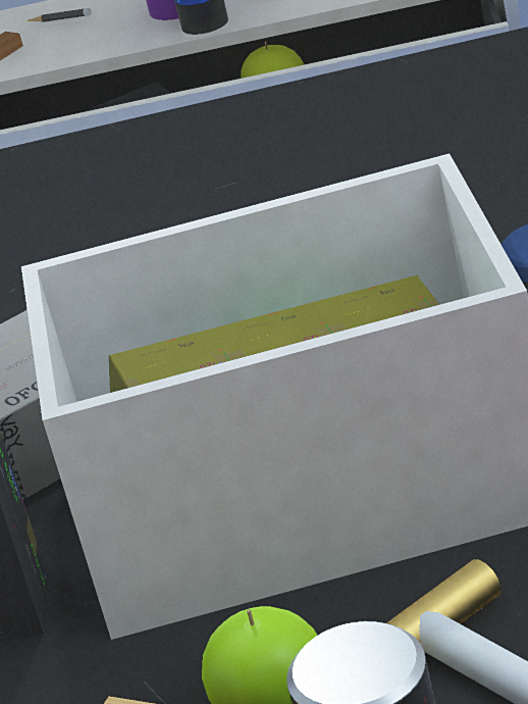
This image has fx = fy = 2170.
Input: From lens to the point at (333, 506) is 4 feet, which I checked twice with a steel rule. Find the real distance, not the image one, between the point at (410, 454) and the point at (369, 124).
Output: 2 feet
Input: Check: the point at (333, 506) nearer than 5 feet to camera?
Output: yep
